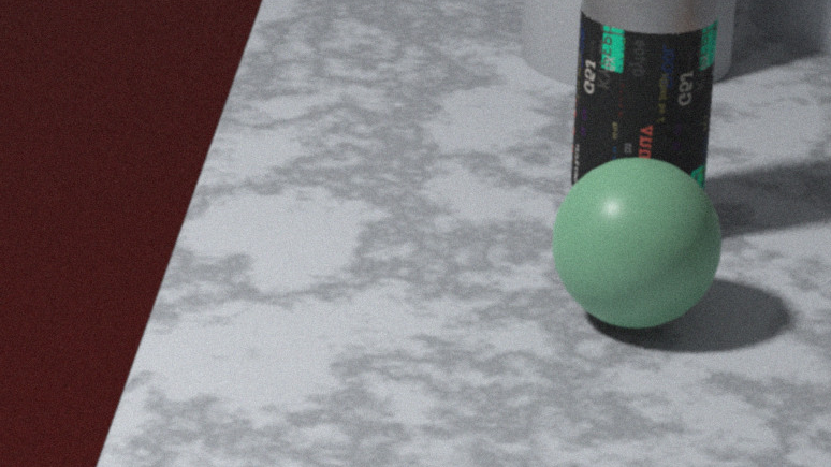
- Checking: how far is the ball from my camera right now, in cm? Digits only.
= 91.1
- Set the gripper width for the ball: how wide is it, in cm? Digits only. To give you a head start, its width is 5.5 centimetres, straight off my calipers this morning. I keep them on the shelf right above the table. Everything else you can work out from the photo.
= 5.5
